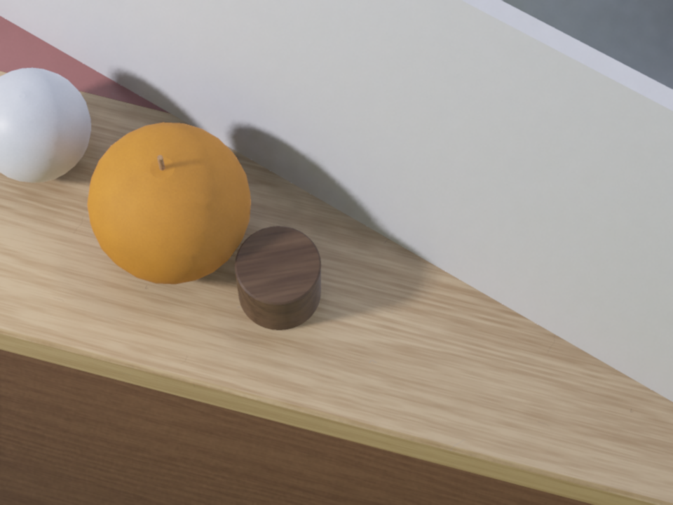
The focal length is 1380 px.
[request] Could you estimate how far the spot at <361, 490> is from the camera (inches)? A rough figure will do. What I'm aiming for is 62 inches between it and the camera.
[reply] 60
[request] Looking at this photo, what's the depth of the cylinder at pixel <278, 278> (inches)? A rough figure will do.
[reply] 25
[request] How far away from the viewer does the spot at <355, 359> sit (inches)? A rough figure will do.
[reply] 26
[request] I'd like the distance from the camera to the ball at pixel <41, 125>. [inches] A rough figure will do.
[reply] 26
